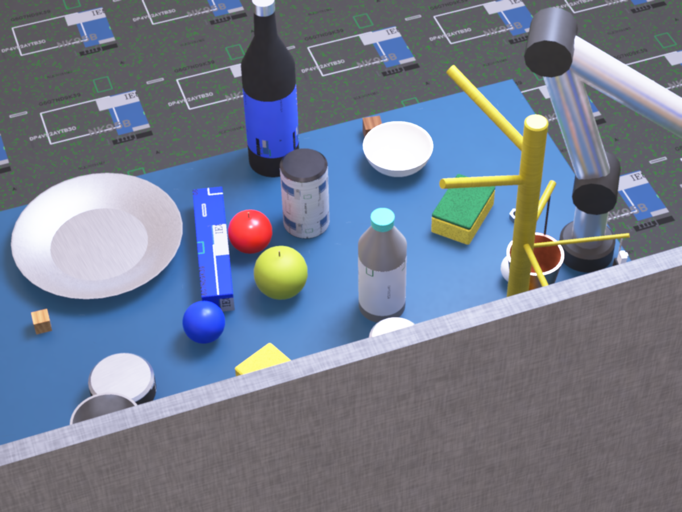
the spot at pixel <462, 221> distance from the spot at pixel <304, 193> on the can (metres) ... 0.2
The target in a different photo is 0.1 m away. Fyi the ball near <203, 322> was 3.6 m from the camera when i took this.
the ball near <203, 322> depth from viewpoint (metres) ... 3.6
